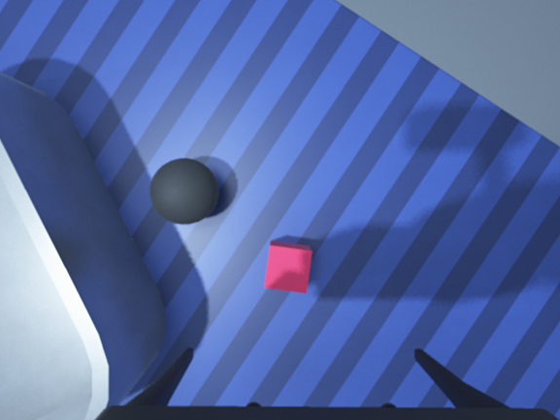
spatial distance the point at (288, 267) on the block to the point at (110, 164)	145 millimeters
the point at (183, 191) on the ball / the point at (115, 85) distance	106 millimeters
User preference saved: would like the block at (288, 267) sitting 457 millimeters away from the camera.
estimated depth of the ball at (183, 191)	199 millimeters
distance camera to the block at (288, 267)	216 millimeters
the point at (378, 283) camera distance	243 millimeters
